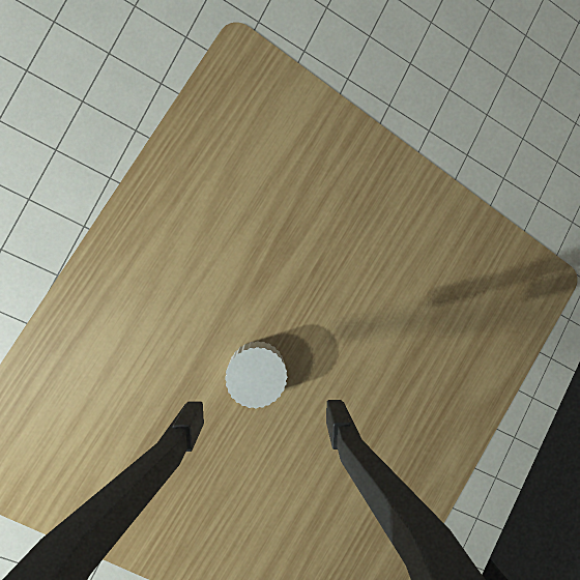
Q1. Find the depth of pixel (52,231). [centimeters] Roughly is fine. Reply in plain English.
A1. About 20 centimetres.

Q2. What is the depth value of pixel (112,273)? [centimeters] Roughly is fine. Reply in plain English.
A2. 21 centimetres from the camera.

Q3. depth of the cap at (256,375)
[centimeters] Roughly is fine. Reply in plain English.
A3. Maybe 20 centimetres.

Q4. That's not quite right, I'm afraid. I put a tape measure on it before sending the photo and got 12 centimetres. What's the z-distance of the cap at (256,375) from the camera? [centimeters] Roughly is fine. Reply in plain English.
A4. The camera is 12 centimetres from the cap at (256,375).

